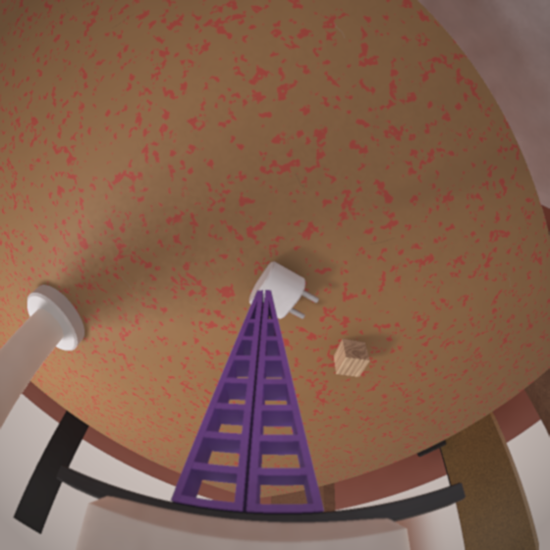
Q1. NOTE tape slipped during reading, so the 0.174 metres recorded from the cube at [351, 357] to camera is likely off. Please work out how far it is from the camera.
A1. ~0.219 metres.

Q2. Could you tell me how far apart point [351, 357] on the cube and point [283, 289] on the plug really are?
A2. ~0.092 metres.

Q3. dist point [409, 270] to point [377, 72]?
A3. ~0.152 metres.

